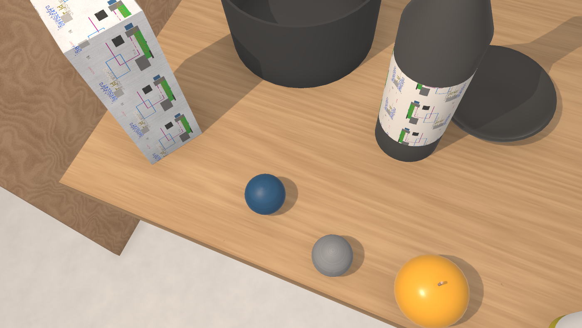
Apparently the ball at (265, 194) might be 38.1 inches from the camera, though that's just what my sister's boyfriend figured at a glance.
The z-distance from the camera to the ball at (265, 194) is 18.5 inches.
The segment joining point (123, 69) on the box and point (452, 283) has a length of 13.9 inches.
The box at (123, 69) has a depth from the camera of 15.9 inches.
